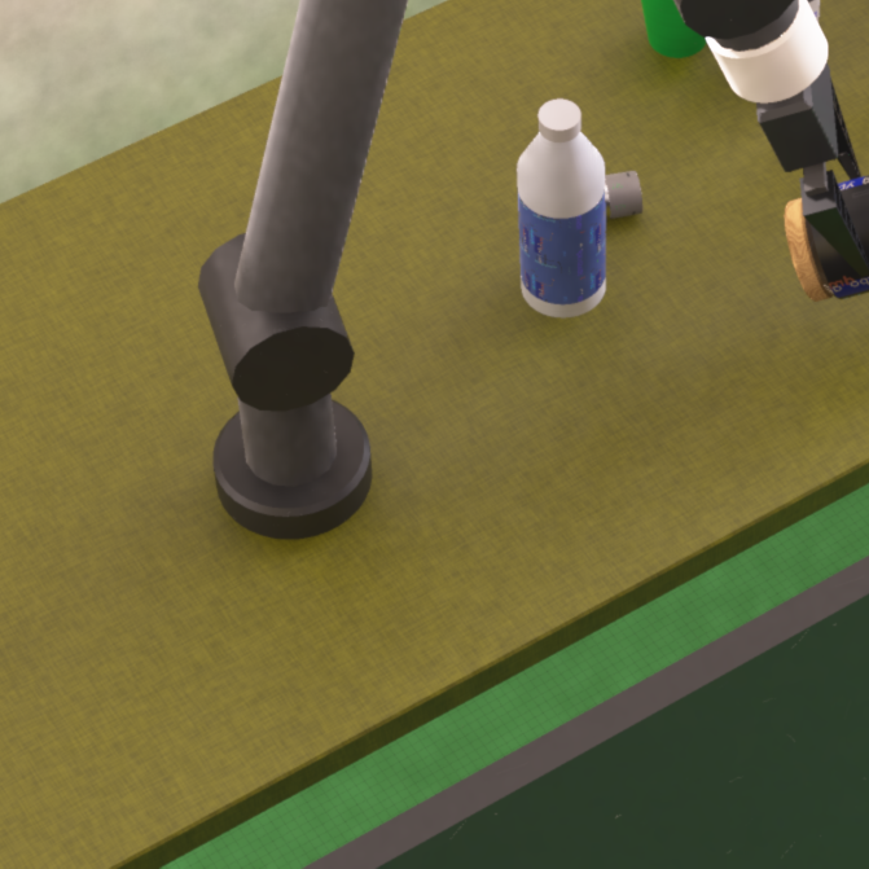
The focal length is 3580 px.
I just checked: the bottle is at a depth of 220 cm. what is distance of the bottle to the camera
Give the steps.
Distance = 220.0 cm (your figure)
No estimate is needed, so the answer is 220.0 cm.
